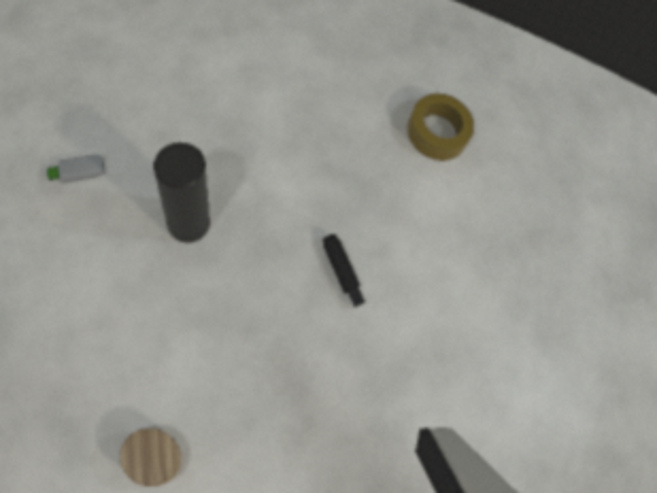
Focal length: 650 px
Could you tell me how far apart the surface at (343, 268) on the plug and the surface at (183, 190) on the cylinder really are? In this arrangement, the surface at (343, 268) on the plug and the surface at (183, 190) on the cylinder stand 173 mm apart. A string stretched from the surface at (343, 268) on the plug to the surface at (183, 190) on the cylinder would measure 173 mm.
